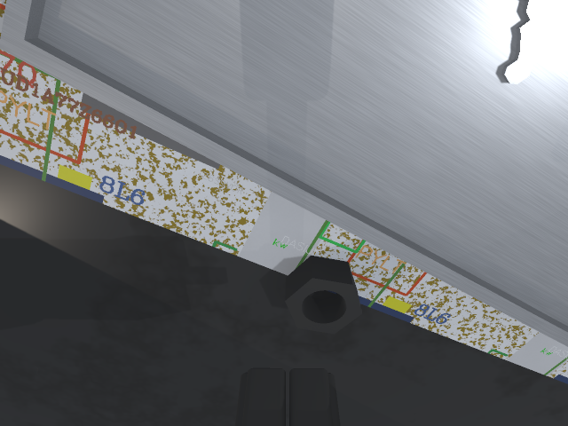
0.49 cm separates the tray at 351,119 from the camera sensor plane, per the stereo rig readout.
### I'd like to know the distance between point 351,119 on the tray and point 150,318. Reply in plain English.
I'd say 15 cm.

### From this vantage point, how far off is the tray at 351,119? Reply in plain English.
That 0.49 cm doesn't fit this picture. I'd estimate 13.9 cm.

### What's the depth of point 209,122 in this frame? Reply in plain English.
Roughly 14.1 cm from the viewpoint.

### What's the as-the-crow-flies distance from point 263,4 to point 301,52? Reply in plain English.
roughly 2 cm

